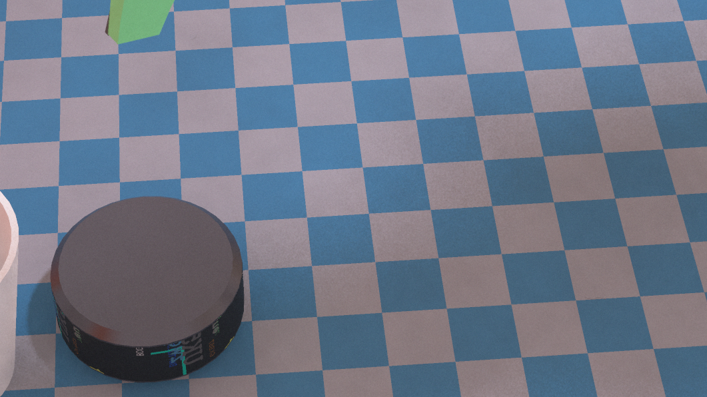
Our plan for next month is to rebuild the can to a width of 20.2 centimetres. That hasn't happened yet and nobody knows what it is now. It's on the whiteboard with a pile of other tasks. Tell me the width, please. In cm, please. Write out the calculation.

Depth: about 76.5 cm
Edge pixels: (54, 302), (242, 275)
Apparent size = sqrt((242 - 54)^2 + (302 - 275)^2) = 190 px
Focal length: about 1750 px
True size = depth * apparent size / focal length = 76.5 * 190 / 1750 = 8.3 cm
